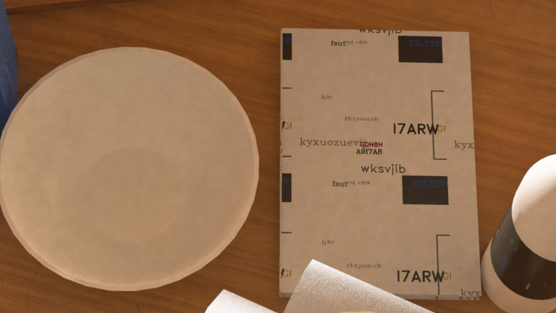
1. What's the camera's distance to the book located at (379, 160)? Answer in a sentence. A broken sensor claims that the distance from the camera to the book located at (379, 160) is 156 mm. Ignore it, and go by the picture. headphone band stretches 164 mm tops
Along the camera's viewing axis, the book located at (379, 160) is 994 mm out.
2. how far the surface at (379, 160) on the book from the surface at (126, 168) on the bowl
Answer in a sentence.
Between the surface at (379, 160) on the book and the surface at (126, 168) on the bowl, the distance is 170 mm.
